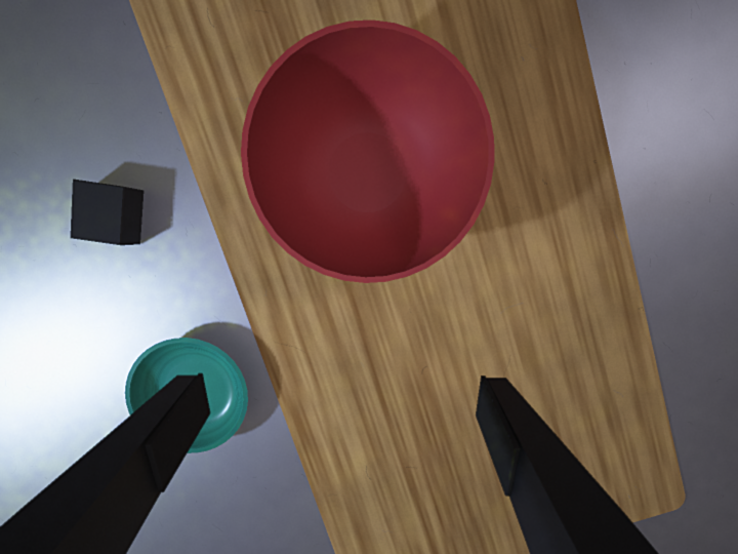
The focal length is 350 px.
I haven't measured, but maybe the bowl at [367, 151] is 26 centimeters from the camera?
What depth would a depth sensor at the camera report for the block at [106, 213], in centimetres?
Approx. 20.8 centimeters.

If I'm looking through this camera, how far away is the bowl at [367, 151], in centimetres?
Approx. 22 centimeters.

